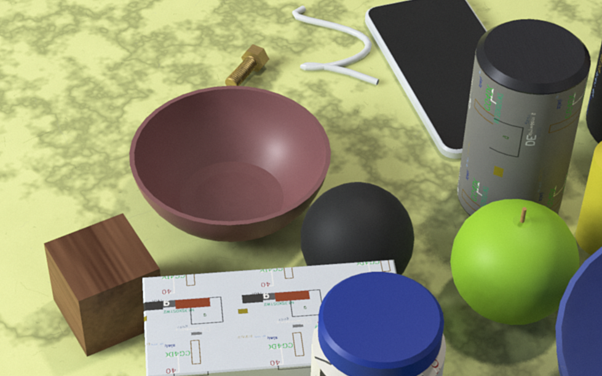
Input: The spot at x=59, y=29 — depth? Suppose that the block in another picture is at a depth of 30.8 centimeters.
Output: 100.3 centimeters
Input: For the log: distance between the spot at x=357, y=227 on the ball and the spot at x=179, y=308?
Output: 12.3 centimeters
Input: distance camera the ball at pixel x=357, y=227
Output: 78.4 centimeters
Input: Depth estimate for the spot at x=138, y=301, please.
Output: 78.6 centimeters
